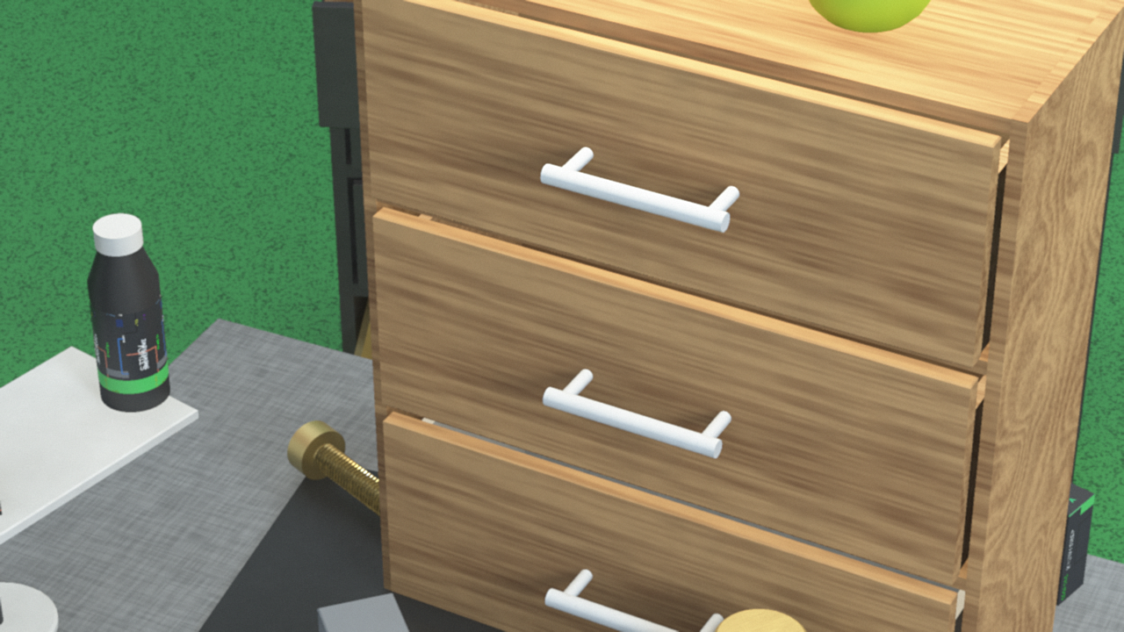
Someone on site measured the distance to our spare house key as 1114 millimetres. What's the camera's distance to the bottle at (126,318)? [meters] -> 1.73
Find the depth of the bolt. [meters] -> 1.89
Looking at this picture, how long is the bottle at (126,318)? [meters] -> 0.13
